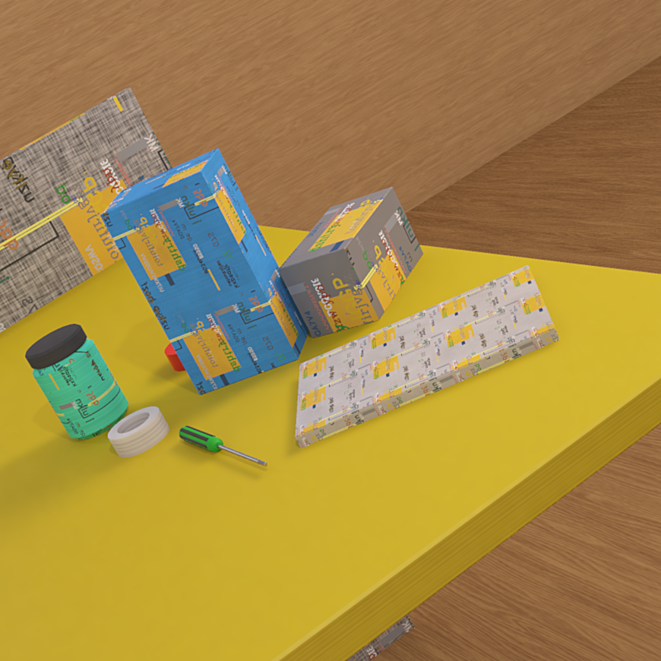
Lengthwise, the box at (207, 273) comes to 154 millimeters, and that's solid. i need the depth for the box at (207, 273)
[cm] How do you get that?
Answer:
True size = 15.4 cm, as given
Endpoints: (156, 175), (257, 374)
Size in the image = √((257 - 156)² + (374 - 175)²) = 223 px
Focal length ≈ 1310 px
Distance = focal length · true size / size in the image = 1310 · 15.4 / 223 = 90.5 cm
